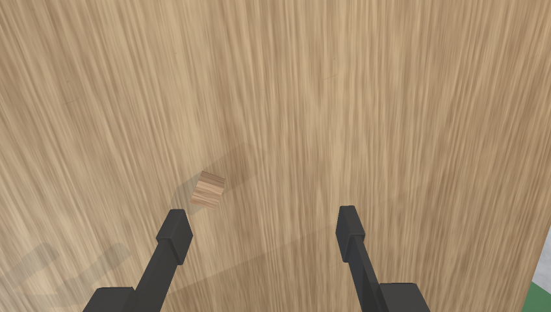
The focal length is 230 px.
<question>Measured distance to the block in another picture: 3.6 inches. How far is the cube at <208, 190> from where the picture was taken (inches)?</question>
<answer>approx. 10.8 inches</answer>
